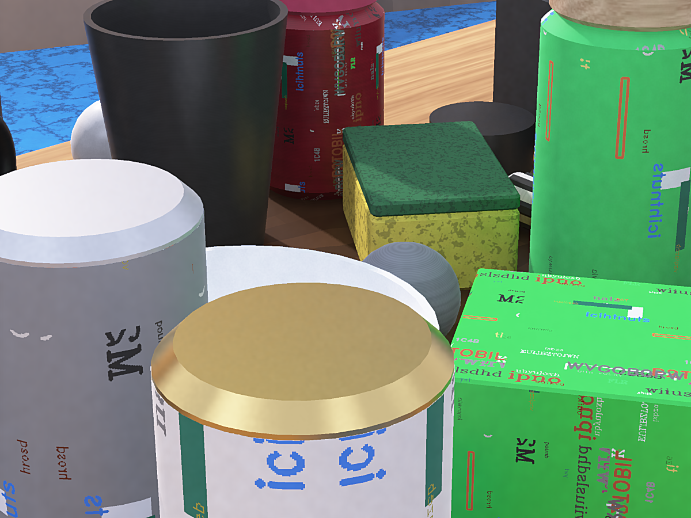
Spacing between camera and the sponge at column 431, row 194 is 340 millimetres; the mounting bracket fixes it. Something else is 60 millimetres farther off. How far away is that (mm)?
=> 400 millimetres
